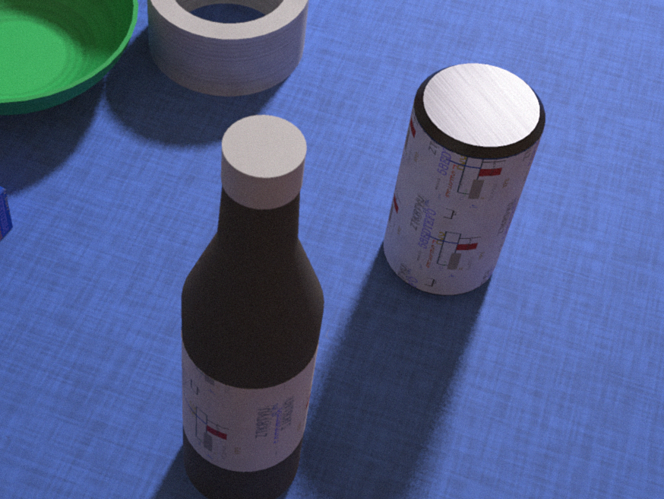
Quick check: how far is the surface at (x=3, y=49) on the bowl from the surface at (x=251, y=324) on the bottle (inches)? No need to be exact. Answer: 15 in
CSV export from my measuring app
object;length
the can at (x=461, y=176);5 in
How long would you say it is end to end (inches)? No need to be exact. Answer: 5 in
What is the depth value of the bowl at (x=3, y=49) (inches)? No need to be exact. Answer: 29 in
